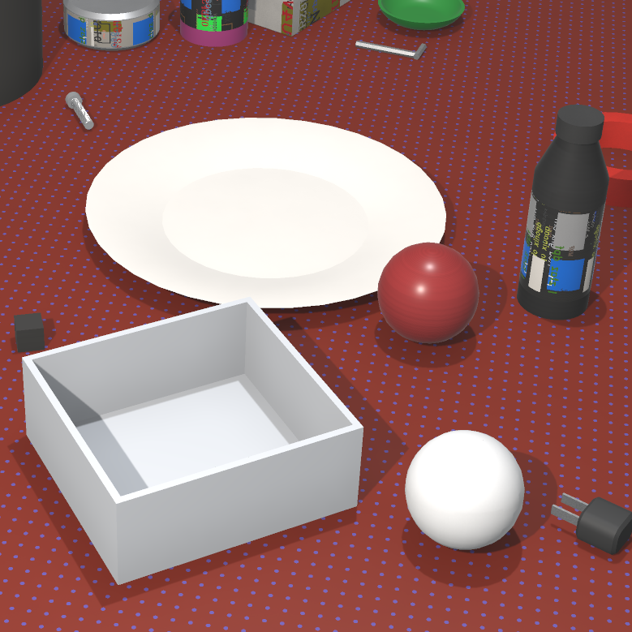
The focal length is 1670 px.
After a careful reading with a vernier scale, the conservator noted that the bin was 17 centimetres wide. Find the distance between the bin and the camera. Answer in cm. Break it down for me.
Real span = 17.0 cm (from the question)
Edge pixels: (52, 477), (328, 386)
Span in pixels = √((328 - 52)² + (477 - 386)²) = 291 px
Depth = focal length · real span / span in pixels = 1670 · 17.0 / 291 = 97.6 cm
